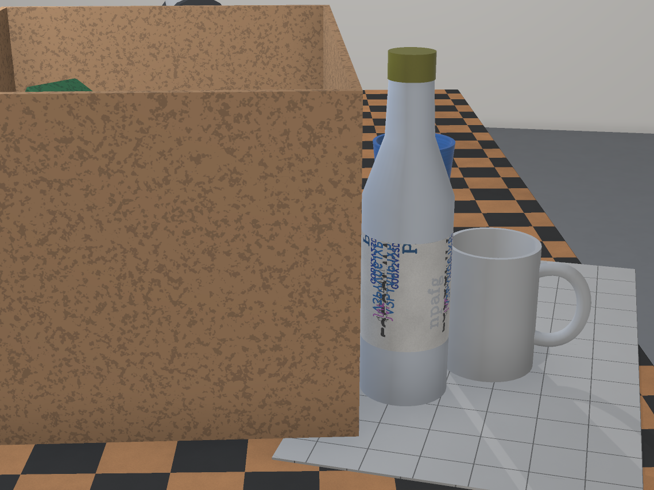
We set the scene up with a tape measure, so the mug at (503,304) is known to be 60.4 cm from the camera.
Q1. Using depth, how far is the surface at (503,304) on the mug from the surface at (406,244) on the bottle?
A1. 8.4 cm

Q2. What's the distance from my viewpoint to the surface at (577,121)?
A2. 356.2 cm

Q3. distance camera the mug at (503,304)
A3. 60.4 cm

